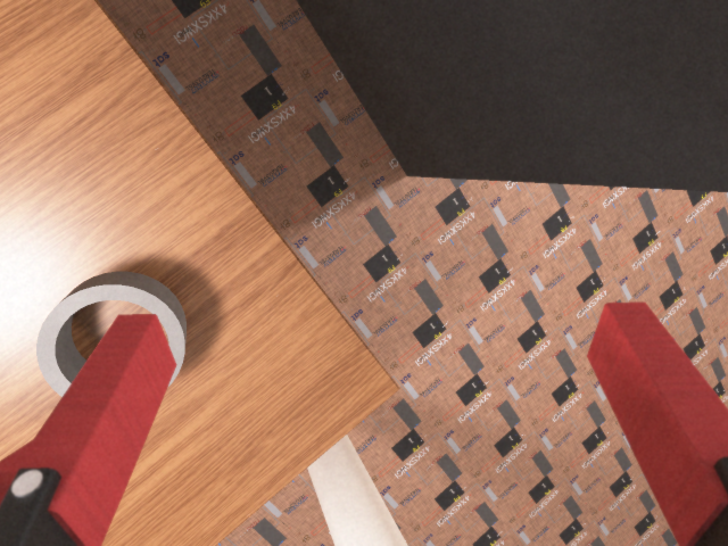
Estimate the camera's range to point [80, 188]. 37.7 cm
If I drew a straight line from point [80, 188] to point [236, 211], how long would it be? 11.7 cm
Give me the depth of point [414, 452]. 137 cm
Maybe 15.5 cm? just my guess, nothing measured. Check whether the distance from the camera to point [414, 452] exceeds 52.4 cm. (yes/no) Yes
